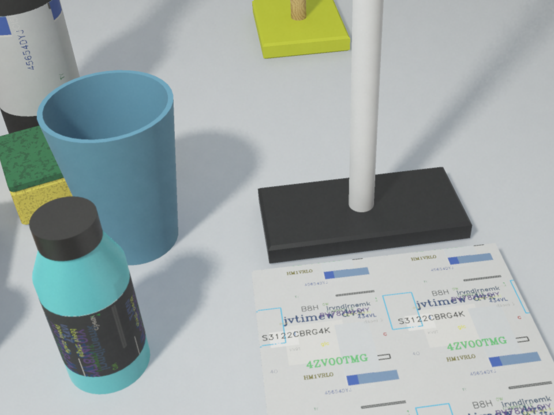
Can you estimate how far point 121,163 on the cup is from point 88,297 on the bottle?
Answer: 86 millimetres
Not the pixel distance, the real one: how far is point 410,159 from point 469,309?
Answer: 156 millimetres
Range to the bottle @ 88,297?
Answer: 335 millimetres
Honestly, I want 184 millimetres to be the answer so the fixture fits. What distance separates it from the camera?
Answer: 335 millimetres
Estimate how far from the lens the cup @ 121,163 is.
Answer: 392 millimetres
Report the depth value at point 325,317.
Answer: 395 millimetres
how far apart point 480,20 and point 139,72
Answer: 384 millimetres
